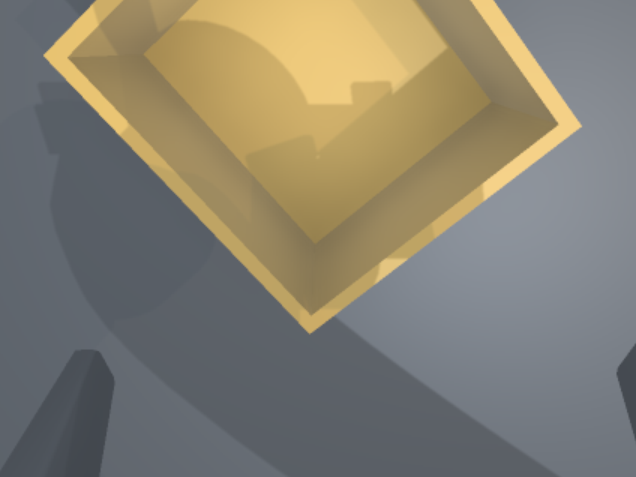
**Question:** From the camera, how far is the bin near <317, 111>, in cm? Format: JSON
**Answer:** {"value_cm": 23.8}

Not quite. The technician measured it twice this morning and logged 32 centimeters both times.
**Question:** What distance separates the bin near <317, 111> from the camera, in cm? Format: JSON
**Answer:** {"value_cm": 32}

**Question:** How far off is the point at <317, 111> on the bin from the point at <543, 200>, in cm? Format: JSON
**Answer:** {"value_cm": 14.3}

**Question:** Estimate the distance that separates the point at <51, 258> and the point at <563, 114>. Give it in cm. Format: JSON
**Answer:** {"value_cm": 29.7}

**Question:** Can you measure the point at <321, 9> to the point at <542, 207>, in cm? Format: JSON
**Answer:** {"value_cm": 17}

